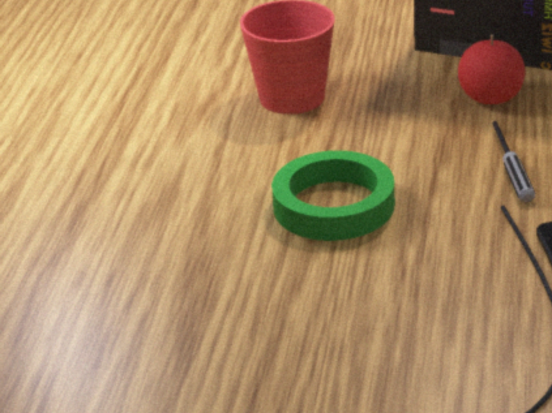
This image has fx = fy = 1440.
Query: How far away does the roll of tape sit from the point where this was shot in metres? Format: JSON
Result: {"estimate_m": 1.189}
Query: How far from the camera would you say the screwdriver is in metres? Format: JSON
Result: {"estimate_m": 1.266}
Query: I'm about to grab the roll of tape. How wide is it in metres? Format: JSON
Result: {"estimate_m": 0.102}
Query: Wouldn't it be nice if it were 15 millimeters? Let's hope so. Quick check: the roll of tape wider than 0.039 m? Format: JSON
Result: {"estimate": true}
